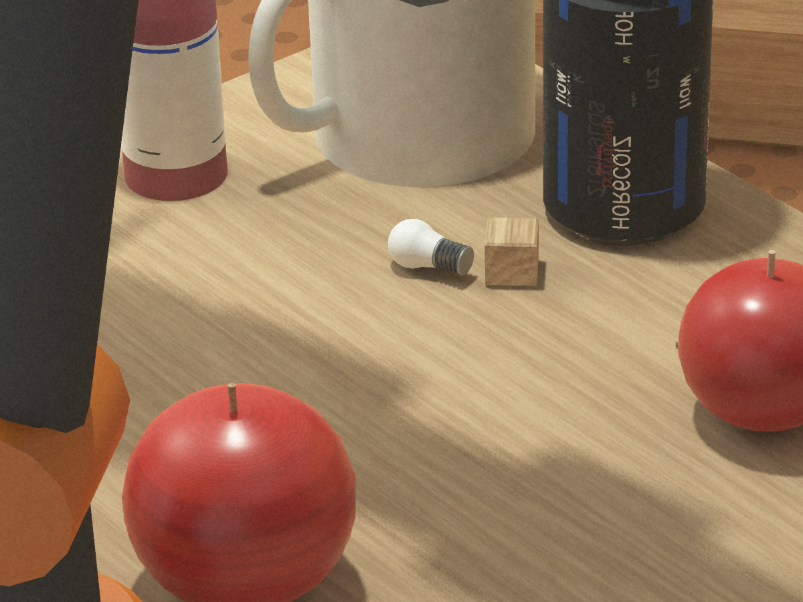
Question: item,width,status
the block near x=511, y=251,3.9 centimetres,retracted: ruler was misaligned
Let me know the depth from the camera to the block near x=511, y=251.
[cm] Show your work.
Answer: True span ≈ 2.0 cm
Edge pixels: (484, 251), (538, 252)
Apparent span = √((538 - 484)² + (252 - 251)²) = 54 px
Focal length ≈ 3000 px
Depth = focal length × true span / apparent span = 3000 × 2.0 / 54 = 111.1 cm
